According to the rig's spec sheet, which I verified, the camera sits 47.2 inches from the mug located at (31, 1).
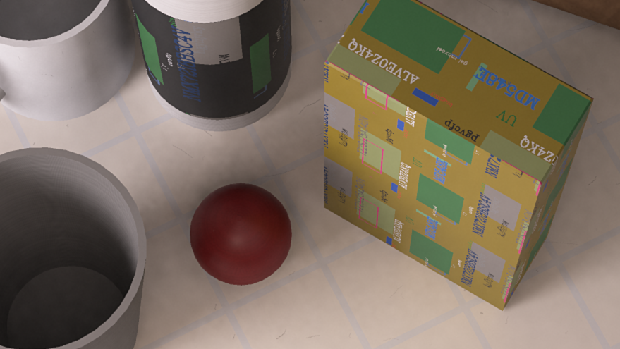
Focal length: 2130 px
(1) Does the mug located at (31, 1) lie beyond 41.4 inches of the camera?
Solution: Yes
